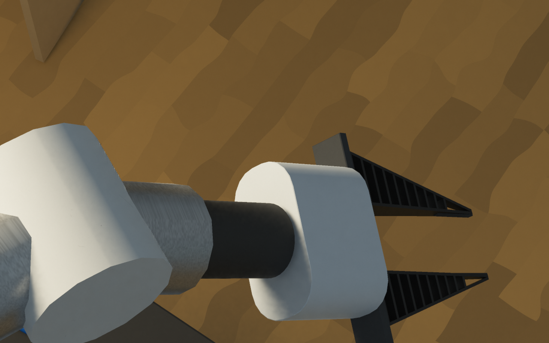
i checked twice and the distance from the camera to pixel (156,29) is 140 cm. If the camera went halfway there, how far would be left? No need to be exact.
70 cm
